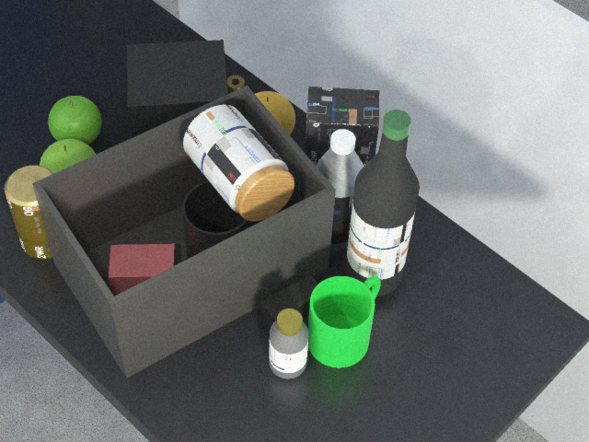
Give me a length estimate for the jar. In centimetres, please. Approximately 15 cm.
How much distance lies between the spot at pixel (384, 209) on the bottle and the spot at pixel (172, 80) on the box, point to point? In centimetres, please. Estimated: 41 cm.
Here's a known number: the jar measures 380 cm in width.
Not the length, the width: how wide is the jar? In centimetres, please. About 8 cm, going by the photo. Is 380 cm a typo?
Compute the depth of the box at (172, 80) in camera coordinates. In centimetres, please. 148 cm.
